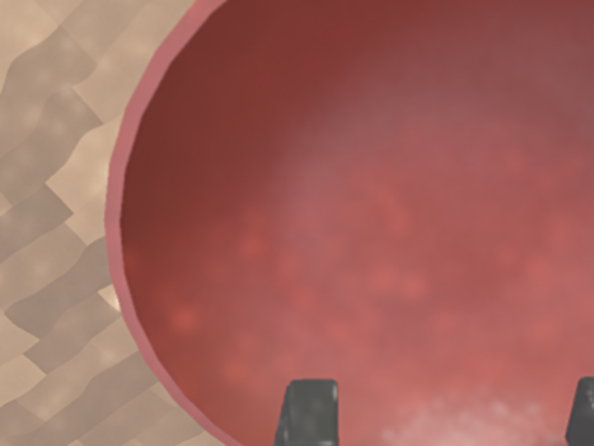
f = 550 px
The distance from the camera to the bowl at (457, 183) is 127 mm.
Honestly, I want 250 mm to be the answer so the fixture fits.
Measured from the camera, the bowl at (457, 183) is 127 mm away.
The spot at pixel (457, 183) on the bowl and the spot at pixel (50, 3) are 98 mm apart.
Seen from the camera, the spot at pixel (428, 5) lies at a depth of 106 mm.
